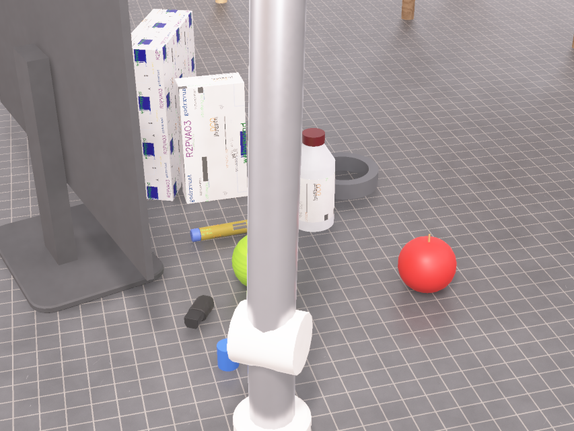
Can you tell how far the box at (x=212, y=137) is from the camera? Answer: around 1269 mm
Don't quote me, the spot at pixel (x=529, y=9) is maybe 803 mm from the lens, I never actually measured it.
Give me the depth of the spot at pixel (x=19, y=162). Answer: around 1427 mm
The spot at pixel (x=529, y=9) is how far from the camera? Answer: around 2081 mm
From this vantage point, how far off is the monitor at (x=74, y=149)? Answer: around 1047 mm
